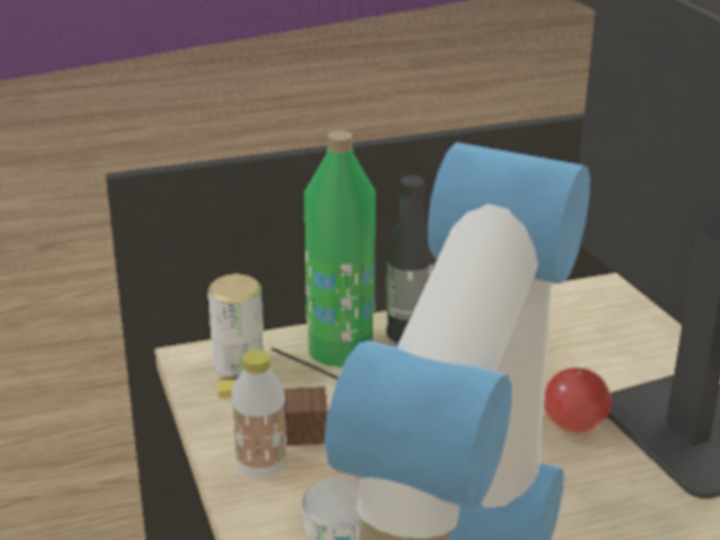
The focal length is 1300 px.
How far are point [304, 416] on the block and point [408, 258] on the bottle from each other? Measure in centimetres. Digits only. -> 27.3
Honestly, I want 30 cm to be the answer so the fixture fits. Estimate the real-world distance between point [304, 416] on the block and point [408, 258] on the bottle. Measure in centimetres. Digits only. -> 27.3
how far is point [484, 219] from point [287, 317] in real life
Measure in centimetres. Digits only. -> 118.2
